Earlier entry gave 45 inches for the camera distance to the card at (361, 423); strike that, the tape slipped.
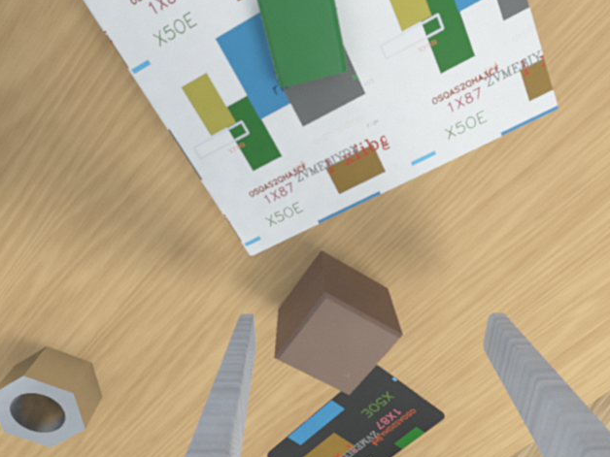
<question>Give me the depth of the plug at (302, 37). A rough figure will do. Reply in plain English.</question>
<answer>Around 5 inches.</answer>
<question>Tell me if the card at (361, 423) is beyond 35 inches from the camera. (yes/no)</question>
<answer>no</answer>
